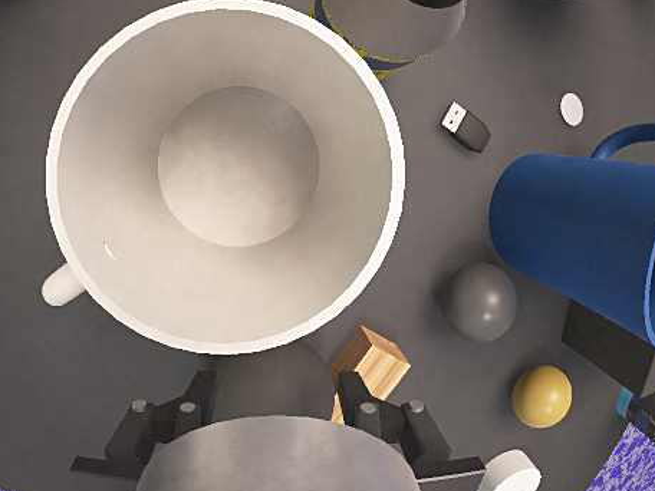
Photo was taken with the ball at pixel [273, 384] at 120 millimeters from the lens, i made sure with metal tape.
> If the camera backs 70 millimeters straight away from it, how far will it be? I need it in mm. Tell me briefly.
That would be 190 millimeters.
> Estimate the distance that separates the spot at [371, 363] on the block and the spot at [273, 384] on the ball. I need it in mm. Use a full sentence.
The segment joining the spot at [371, 363] on the block and the spot at [273, 384] on the ball has a length of 47 millimeters.
